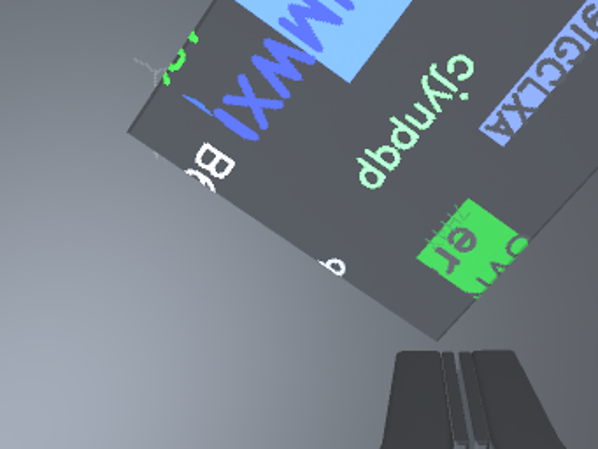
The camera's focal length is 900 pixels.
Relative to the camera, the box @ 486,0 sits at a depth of 164 millimeters.
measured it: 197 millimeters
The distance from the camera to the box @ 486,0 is 197 millimeters.
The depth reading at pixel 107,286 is 298 millimeters.
